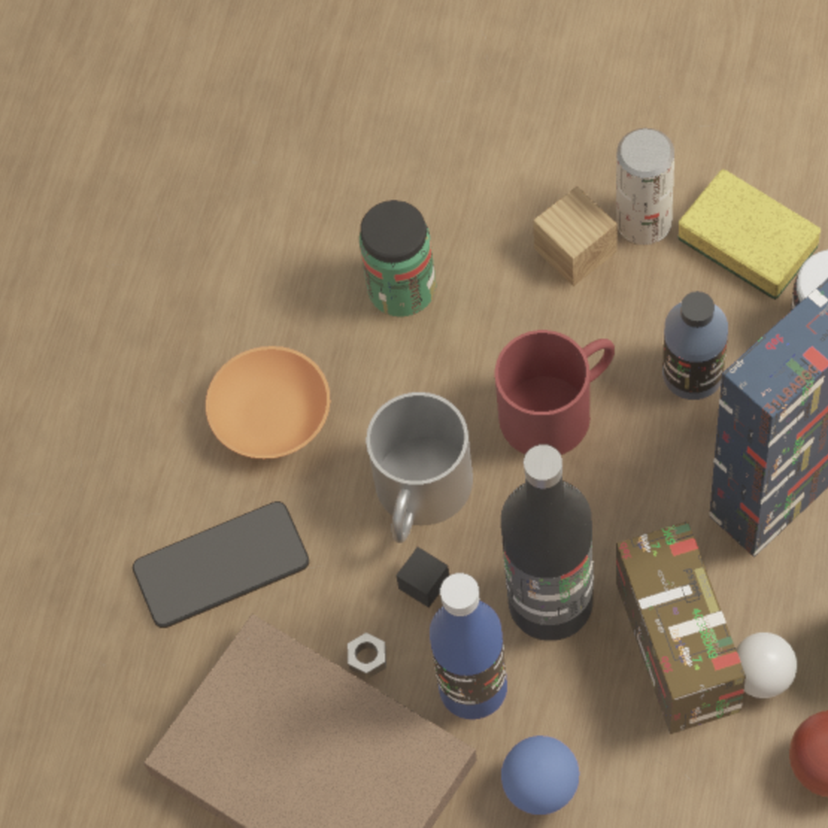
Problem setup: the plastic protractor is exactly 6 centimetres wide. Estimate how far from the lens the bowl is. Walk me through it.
Physical size: about 11.2 cm
Edge pixels: (206, 402), (328, 402)
Size in pixels = 328 - 206 = 122 px
Focal length: about 2570 px
Depth = focal length * physical size / size in pixels = 2570 * 11.2 / 122 = 235.9 cm
